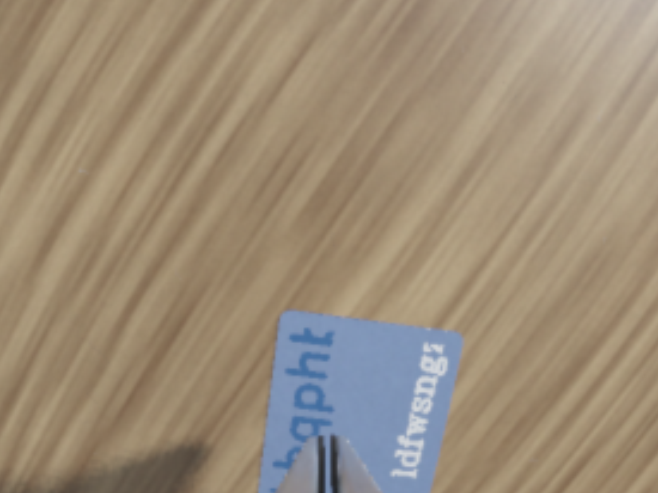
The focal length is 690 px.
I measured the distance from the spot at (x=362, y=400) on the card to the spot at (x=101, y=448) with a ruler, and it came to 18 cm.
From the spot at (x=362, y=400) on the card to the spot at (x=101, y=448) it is 18 cm.
